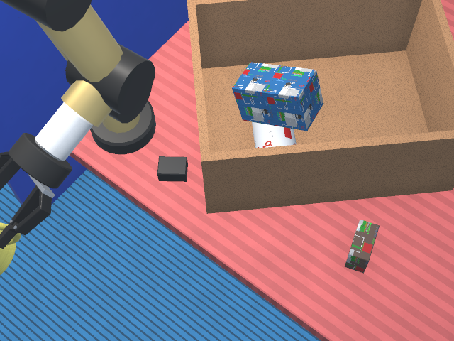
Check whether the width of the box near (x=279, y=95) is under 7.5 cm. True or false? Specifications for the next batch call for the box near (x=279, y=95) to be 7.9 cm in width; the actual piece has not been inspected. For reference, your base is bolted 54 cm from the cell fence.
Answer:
False
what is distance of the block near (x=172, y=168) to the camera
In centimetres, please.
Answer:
111.5 cm
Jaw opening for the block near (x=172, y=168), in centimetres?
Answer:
4.9 cm
